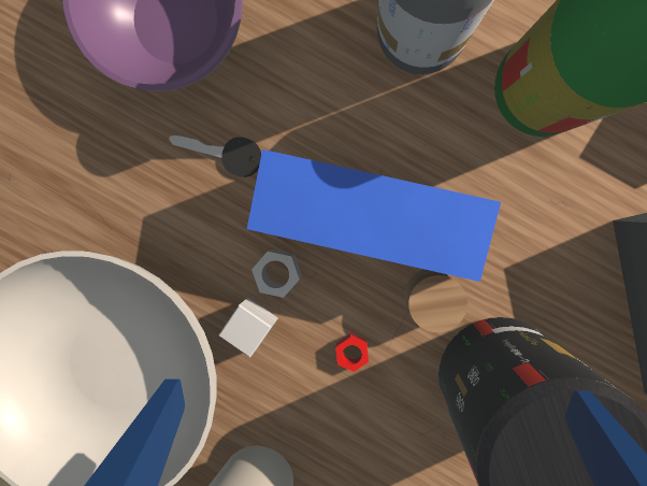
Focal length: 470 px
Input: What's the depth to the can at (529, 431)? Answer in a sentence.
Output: The depth is 0.182 m.
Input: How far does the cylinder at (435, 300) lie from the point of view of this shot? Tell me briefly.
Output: Looks like 0.261 m.
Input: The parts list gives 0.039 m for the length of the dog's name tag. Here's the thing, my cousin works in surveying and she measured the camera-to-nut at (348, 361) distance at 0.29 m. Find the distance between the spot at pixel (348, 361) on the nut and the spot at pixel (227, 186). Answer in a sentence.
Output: It comes to 0.132 m.
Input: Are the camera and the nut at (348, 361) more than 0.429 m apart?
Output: No
